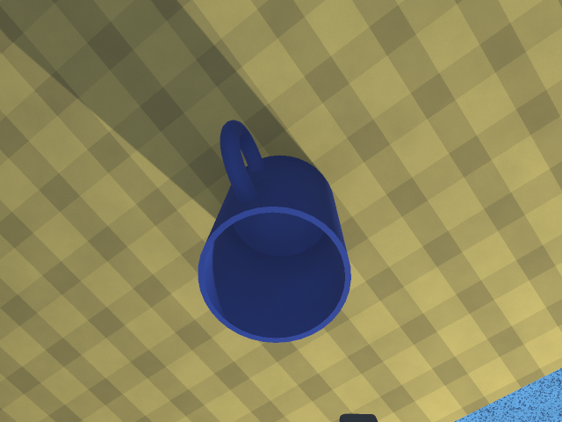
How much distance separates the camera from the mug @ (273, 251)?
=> About 33.3 centimeters.
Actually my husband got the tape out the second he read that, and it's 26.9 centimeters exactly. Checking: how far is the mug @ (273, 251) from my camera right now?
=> The camera is 26.9 centimeters from the mug @ (273, 251).
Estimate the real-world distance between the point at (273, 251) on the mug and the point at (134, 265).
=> It comes to 8.5 centimeters.
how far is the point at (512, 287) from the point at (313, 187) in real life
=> 15.1 centimeters
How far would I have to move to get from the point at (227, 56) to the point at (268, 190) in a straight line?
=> Straight line: 8.3 centimeters.
